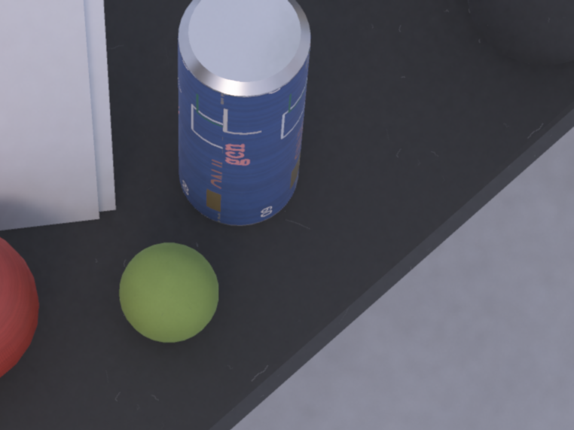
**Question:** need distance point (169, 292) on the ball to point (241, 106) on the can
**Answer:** 9.7 cm

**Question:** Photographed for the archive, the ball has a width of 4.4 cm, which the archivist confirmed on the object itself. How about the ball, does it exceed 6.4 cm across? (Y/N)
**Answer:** N

